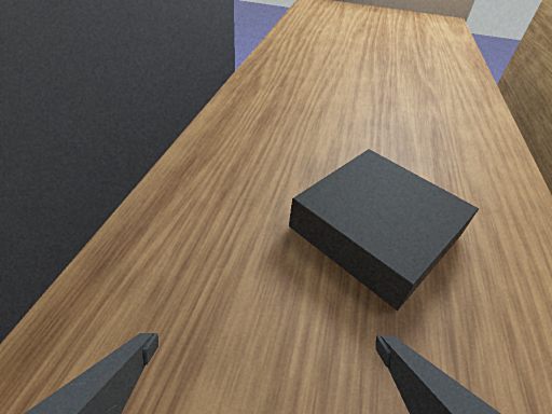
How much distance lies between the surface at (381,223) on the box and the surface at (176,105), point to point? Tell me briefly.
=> They're about 85.5 centimetres apart.
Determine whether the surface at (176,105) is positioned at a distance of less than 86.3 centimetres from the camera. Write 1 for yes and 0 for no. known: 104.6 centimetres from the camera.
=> 0
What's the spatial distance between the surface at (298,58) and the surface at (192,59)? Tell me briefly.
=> It comes to 44.1 centimetres.
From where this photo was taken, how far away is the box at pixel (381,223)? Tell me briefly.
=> The camera is 36.4 centimetres from the box at pixel (381,223).
